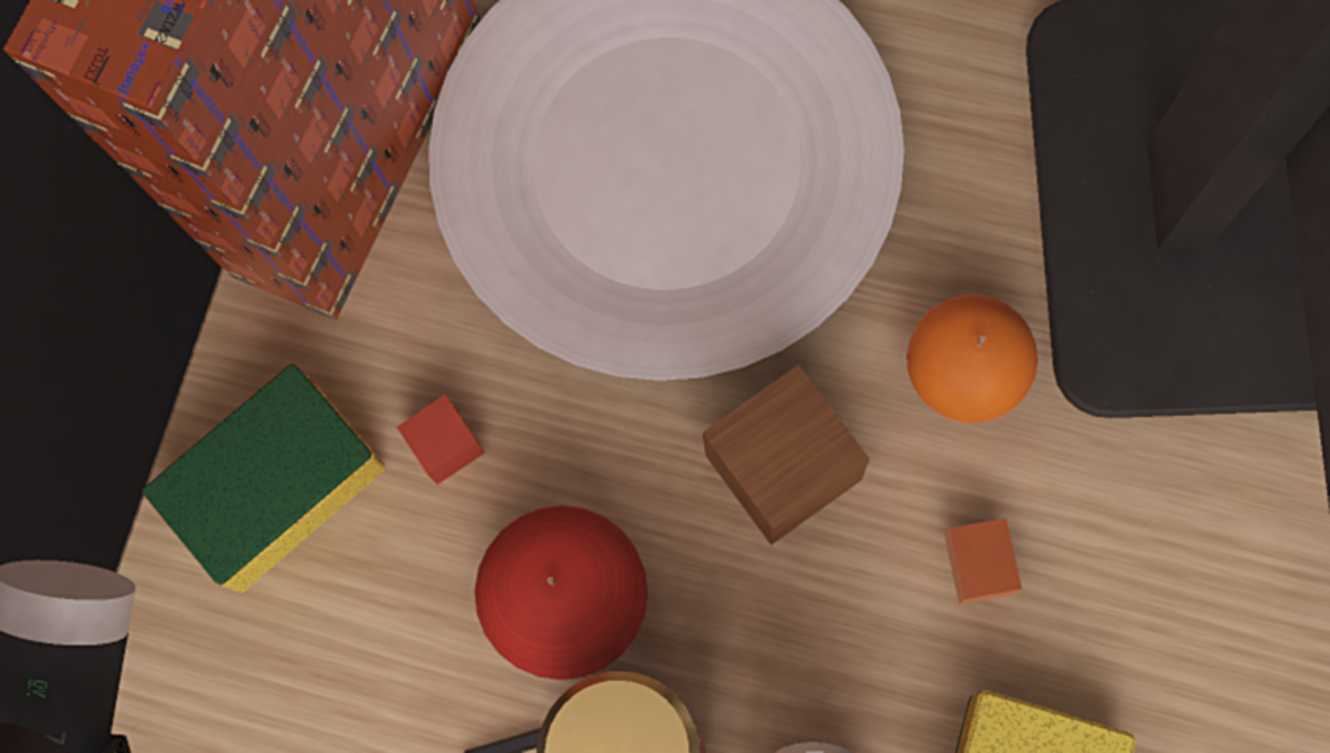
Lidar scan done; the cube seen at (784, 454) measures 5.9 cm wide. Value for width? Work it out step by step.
Physical span ≈ 5.9 cm, as given
So the width is 5.9 cm.
